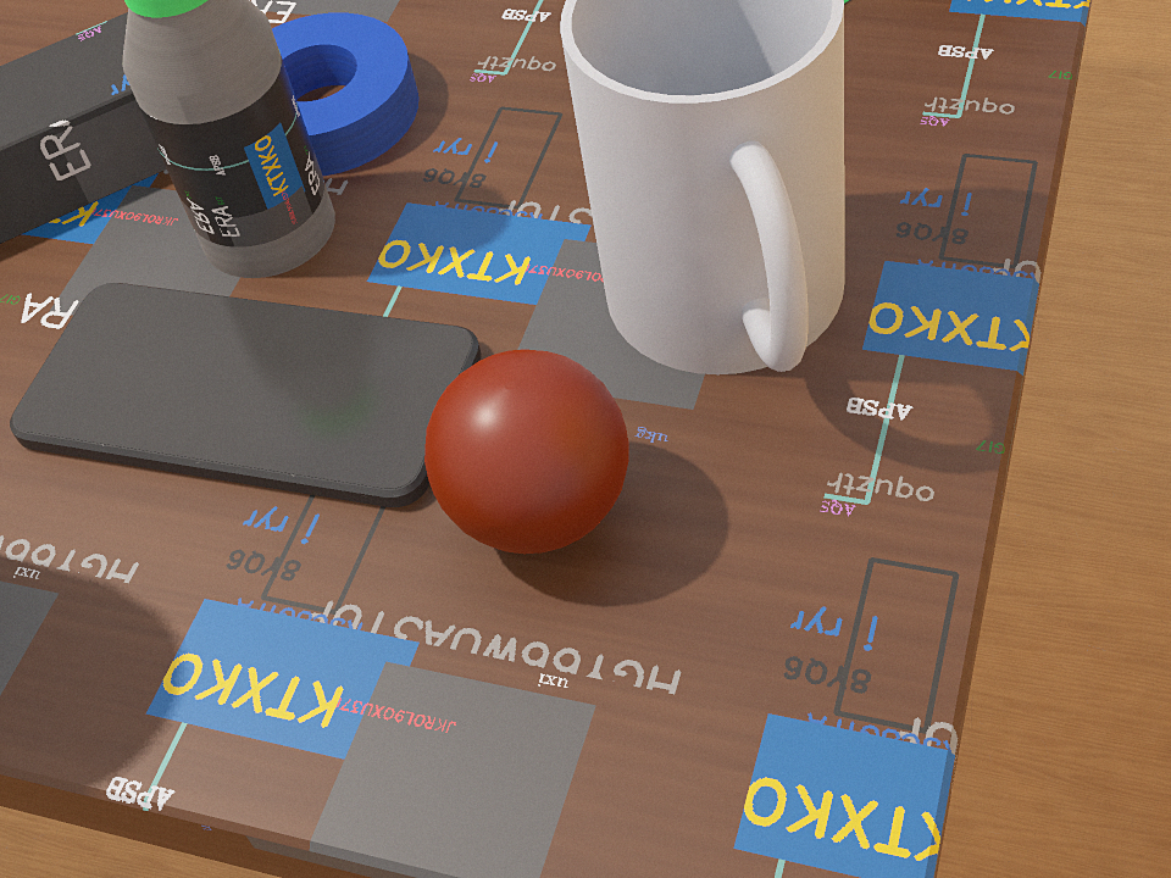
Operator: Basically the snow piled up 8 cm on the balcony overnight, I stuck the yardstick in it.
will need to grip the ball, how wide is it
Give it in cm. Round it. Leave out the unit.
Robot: 5
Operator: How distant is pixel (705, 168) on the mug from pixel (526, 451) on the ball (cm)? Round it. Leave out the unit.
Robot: 9
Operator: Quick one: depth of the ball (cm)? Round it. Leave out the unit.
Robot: 42
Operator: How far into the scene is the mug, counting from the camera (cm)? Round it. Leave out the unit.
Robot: 42
